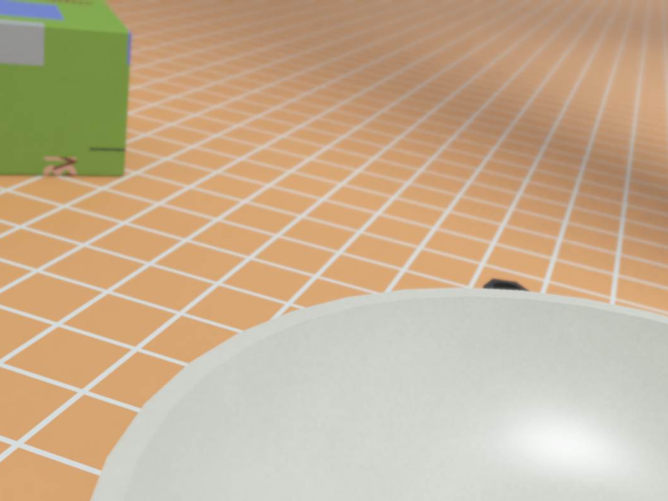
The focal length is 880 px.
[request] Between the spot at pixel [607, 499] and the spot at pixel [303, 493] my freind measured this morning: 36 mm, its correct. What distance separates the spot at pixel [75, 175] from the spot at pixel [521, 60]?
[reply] Straight line: 266 mm.
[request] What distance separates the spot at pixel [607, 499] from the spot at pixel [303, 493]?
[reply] It comes to 36 mm.
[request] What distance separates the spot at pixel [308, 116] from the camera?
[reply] That's 250 mm.
